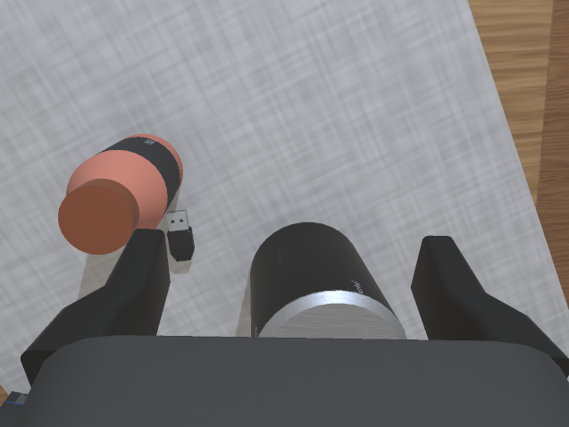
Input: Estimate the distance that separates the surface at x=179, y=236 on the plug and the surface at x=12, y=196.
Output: 4.1 in
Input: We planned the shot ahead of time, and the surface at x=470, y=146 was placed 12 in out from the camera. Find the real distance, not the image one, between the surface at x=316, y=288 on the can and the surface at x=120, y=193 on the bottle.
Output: 3.6 in
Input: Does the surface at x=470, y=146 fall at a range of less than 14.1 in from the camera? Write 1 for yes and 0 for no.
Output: 1
